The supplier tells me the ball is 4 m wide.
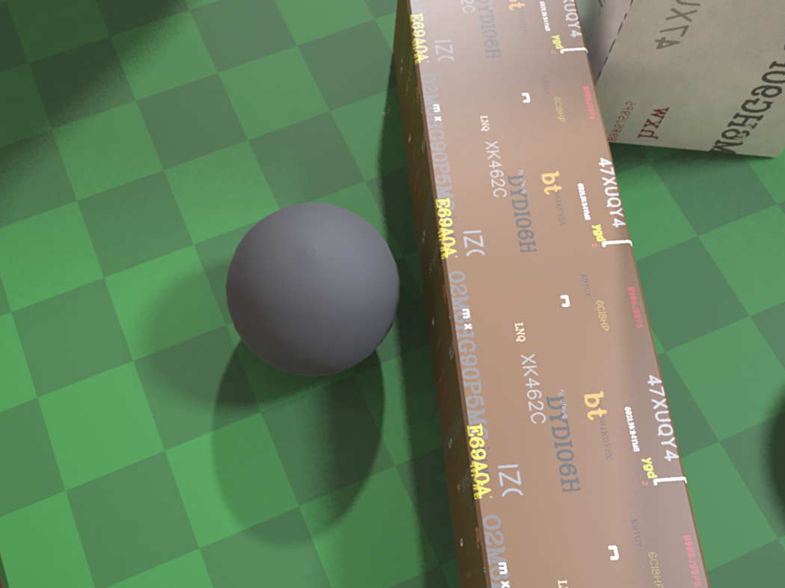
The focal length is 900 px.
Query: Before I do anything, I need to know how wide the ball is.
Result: 4 m can't be right. It looks like about 4 cm.
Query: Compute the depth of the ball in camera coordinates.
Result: around 20 cm
